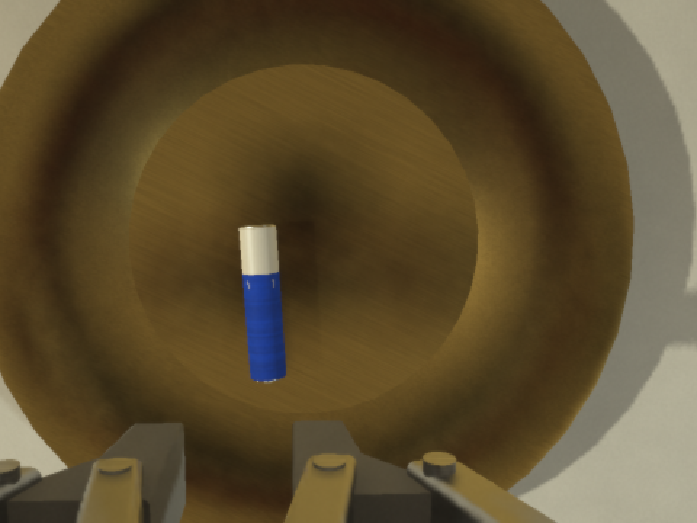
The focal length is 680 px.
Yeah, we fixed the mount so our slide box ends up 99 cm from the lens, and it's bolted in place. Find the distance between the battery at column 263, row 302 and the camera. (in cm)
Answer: 19
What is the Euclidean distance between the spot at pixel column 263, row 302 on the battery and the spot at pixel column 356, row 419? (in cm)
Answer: 4.7
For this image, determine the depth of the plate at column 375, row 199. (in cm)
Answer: 19.9
